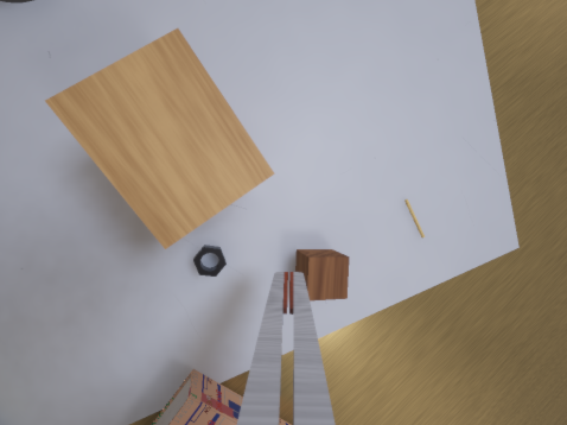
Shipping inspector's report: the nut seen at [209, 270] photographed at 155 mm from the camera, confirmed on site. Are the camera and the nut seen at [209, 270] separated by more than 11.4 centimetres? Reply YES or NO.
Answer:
YES.
